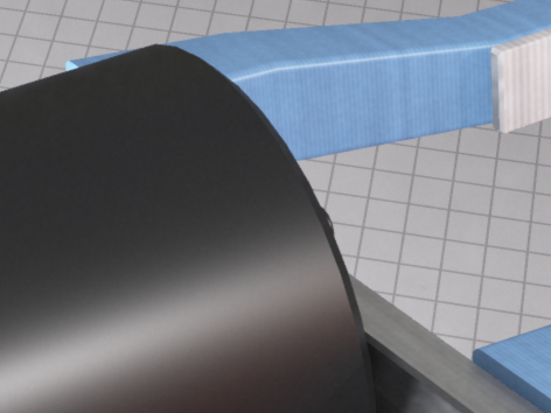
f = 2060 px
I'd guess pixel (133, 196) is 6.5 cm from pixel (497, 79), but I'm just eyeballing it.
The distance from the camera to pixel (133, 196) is 19.7 cm.
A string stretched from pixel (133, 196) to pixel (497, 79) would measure 8.4 cm.
